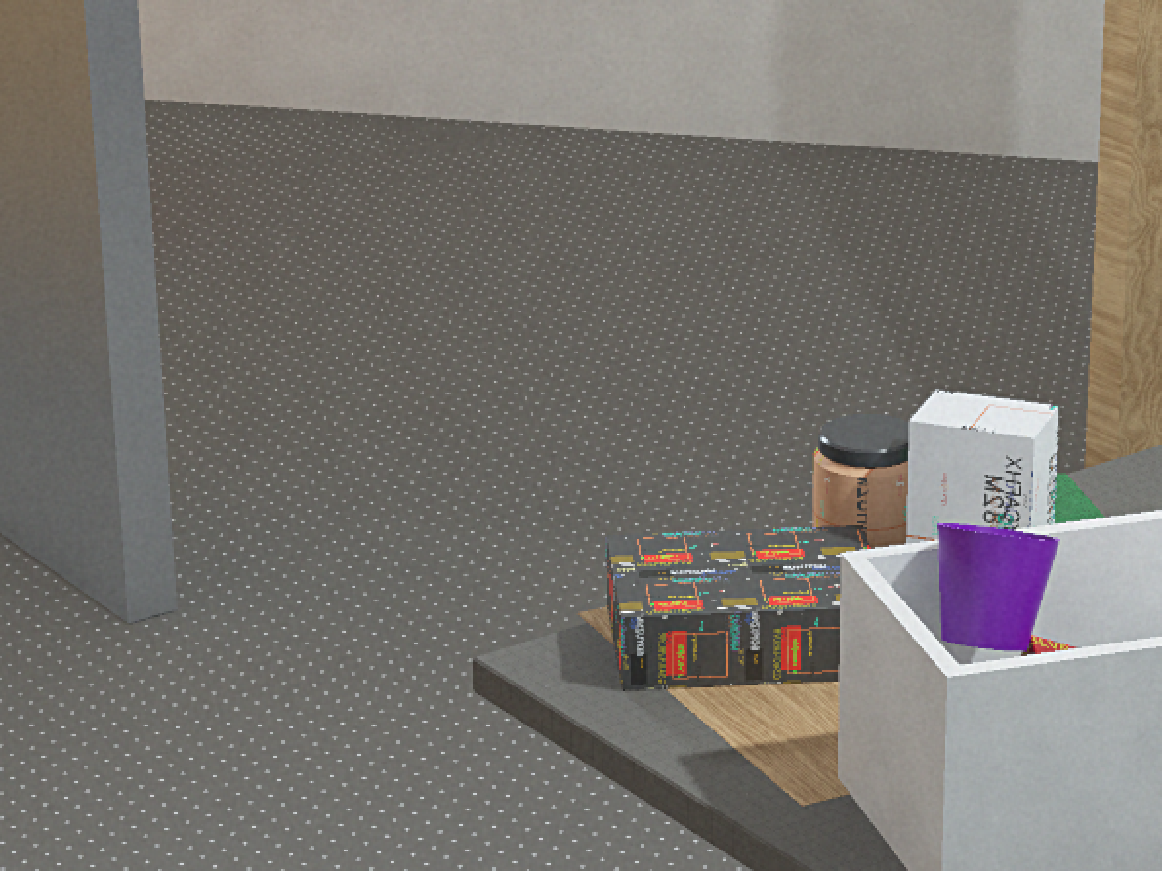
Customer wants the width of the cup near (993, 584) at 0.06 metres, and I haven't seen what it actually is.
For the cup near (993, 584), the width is 0.07 metres.
